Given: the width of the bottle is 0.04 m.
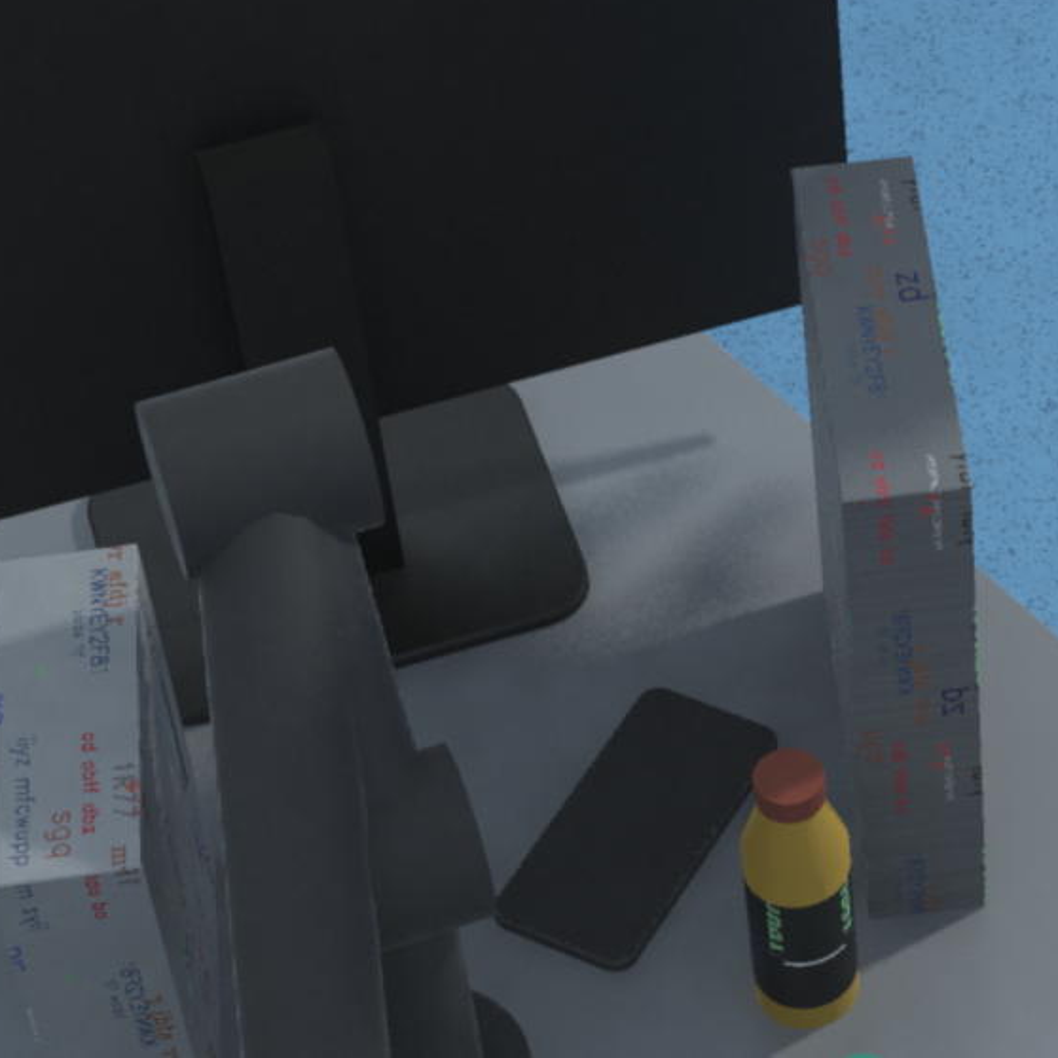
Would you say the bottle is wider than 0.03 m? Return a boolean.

true

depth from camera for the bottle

1.6 m

